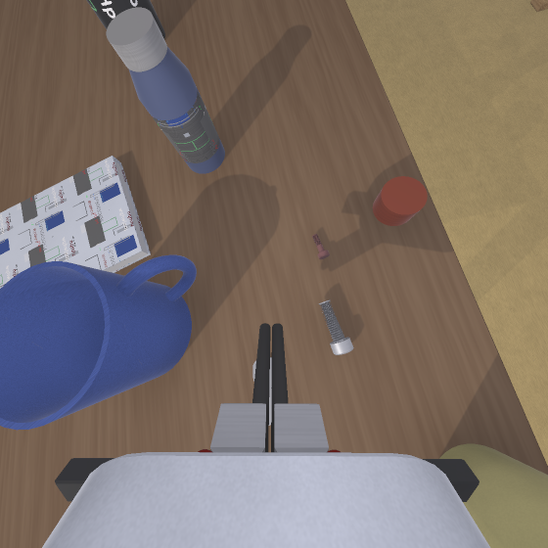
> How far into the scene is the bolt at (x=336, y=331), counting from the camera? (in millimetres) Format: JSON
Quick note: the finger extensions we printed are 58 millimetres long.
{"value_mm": 153}
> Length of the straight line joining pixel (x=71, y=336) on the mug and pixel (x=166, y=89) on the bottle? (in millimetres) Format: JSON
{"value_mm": 194}
